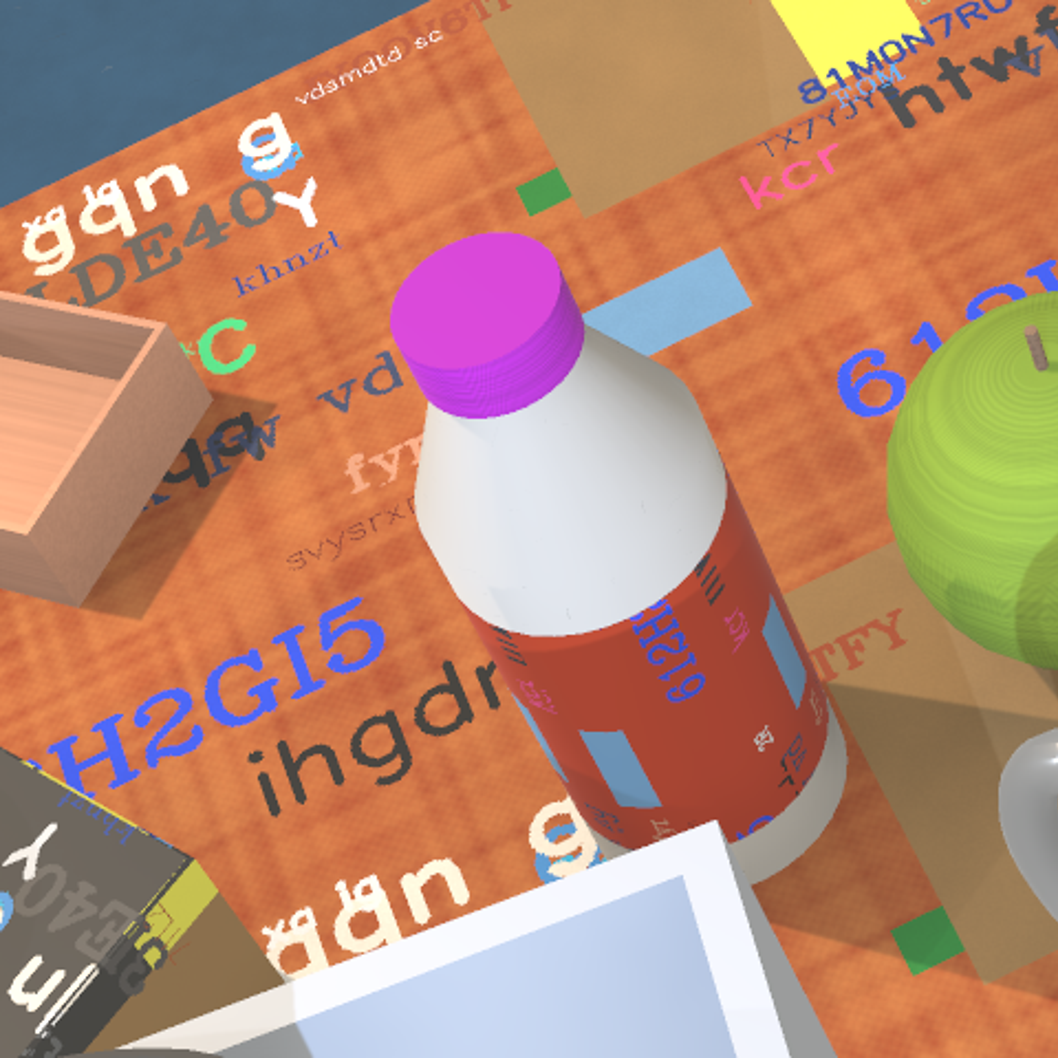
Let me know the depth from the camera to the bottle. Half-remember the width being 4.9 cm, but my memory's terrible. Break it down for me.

Actual span ≈ 5.1 cm
Opposite edges: (476, 627), (737, 497)
Apparent span = √((737 - 476)² + (627 - 497)²) = 292 px
Focal length ≈ 3400 px
Depth = focal length × actual span / apparent span = 3400 × 5.1 / 292 = 59.4 cm
